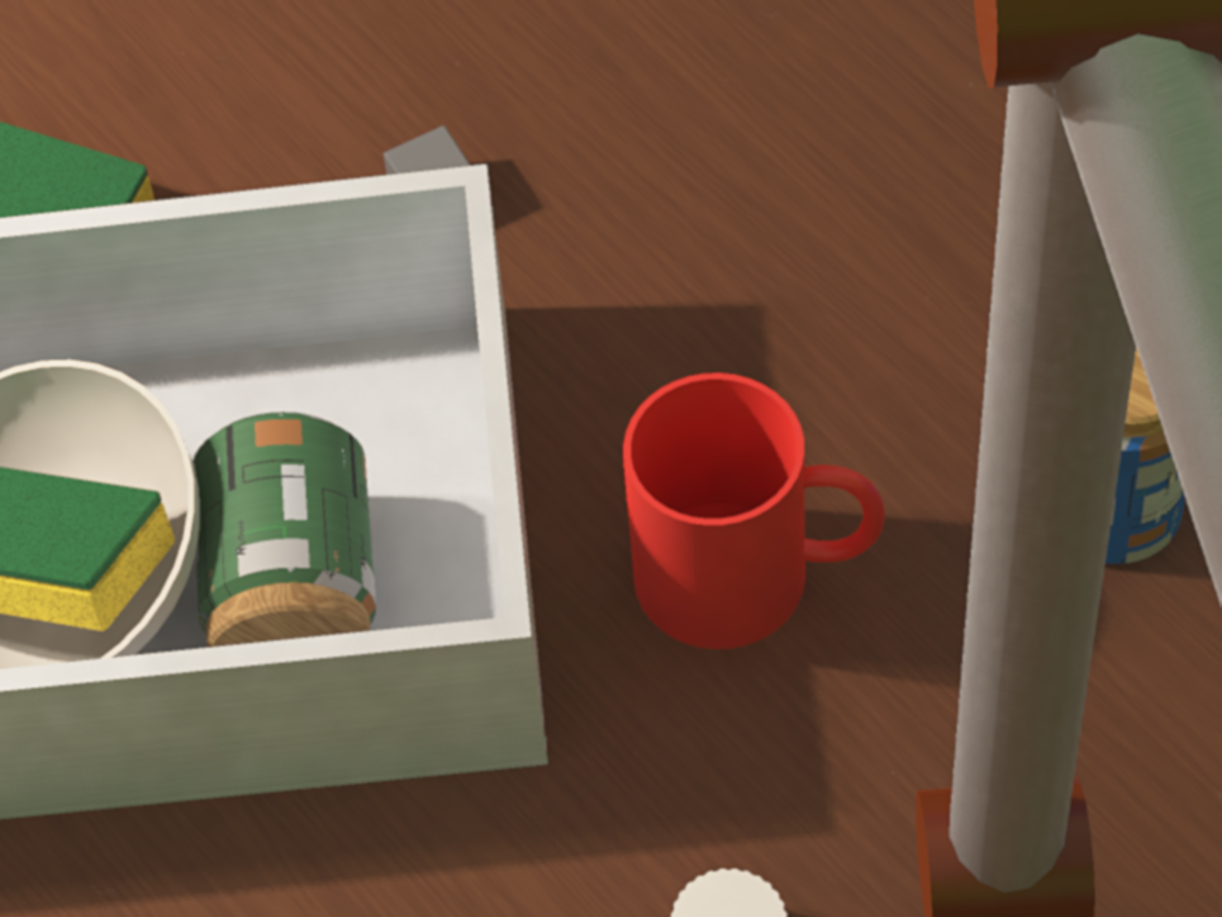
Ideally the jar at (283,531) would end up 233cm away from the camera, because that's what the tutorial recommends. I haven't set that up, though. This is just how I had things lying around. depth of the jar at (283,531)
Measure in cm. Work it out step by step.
Physical size ≈ 8.0 cm
Edges: (198, 532), (369, 520)
Apparent size = √((369 − 198)² + (532 − 520)²) = 171 px
Focal length ≈ 3770 px
Distance from the camera = focal length × physical size / apparent size = 3770 × 8.0 / 171 = 176.4 cm
